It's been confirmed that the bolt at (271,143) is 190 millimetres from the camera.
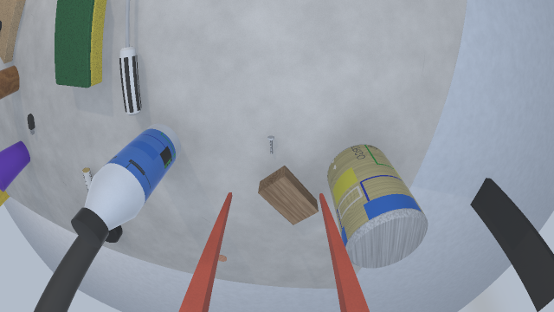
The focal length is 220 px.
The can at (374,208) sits 124 millimetres from the camera.
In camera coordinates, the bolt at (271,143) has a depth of 190 millimetres.
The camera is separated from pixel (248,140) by 194 millimetres.
